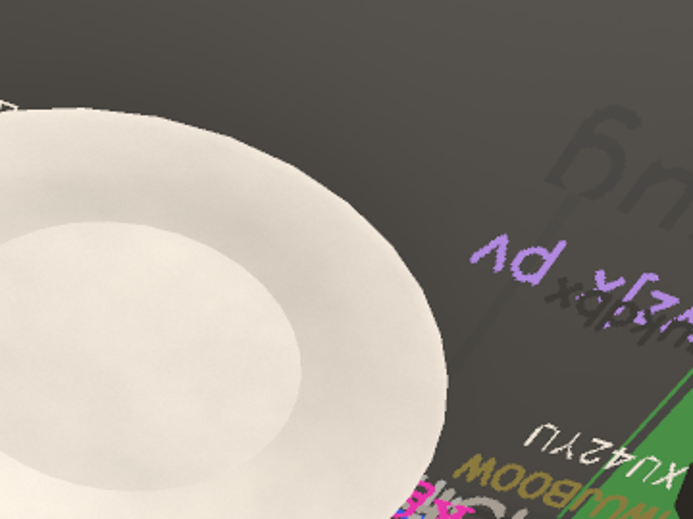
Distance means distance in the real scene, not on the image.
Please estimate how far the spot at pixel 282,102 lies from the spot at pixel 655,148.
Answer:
around 9.4 cm
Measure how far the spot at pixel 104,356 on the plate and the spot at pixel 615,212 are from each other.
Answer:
around 14.5 cm
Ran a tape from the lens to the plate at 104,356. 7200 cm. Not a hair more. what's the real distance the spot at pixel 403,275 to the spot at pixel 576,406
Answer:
around 9.2 cm
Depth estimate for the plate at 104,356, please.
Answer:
I think there's been a mix-up: it looks like 24.5 cm, not 7200 cm.
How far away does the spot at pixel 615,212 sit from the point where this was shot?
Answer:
around 23.2 cm
